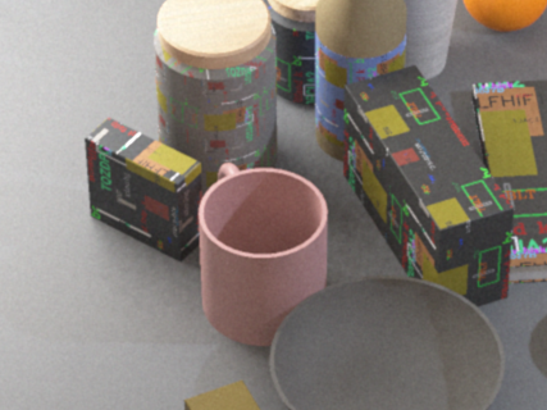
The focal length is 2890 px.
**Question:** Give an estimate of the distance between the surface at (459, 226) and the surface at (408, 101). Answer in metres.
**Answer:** 0.13

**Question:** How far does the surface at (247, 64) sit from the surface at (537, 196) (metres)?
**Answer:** 0.24

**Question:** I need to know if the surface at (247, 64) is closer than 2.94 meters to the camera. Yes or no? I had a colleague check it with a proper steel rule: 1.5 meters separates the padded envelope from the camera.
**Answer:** yes

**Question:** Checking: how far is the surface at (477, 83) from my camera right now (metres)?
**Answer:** 2.18

